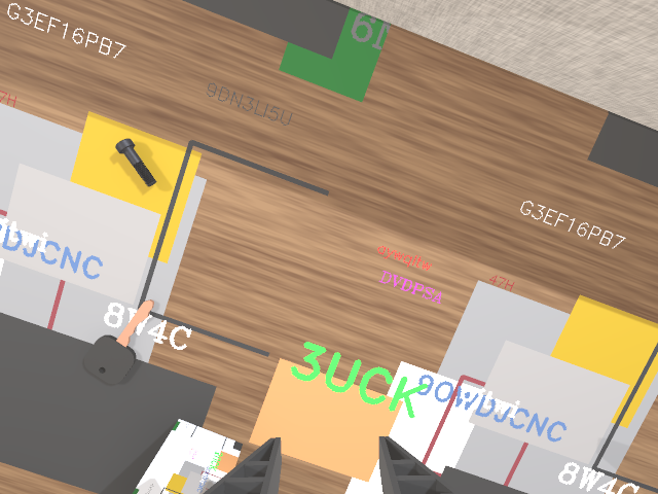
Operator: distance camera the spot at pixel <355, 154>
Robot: 23.6 centimeters.
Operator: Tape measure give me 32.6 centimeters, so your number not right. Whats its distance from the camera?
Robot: 32.6 centimeters.
